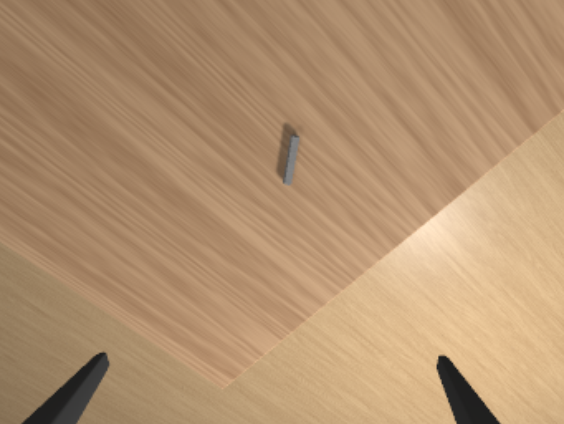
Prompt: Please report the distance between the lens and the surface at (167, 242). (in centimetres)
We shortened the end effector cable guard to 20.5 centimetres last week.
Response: Approx. 44.5 centimetres

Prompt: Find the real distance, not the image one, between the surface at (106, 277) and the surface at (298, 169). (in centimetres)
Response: Approx. 27.3 centimetres

